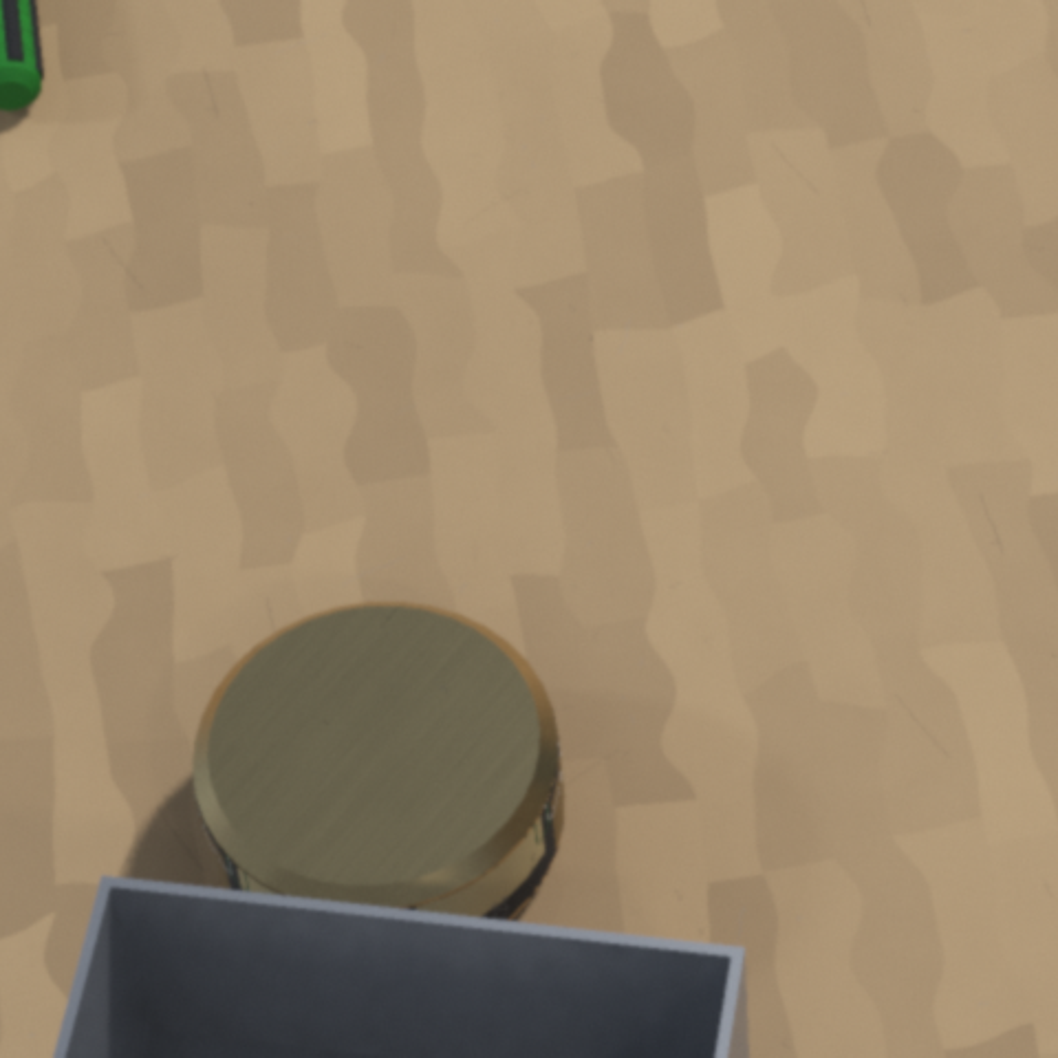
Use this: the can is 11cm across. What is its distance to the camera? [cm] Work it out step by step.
Physical size ≈ 11.0 cm, as given
Edge pixels: (198, 732), (561, 773)
Apparent size = √((561 - 198)² + (773 - 732)²) = 365 px
Focal length ≈ 4080 px
Distance = focal length × physical size / apparent size = 4080 × 11.0 / 365 = 123.0 cm
